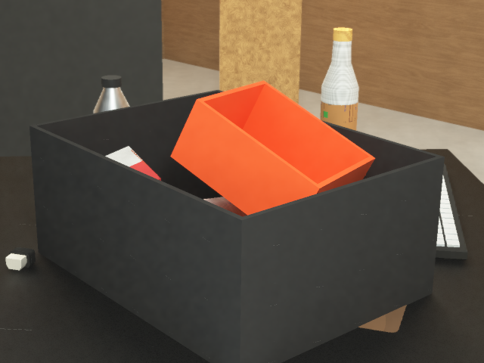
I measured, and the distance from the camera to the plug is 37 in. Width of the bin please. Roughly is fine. ~6 in
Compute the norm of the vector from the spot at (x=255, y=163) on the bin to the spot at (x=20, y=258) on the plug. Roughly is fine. ~12 in
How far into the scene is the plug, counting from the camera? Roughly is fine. 37 in
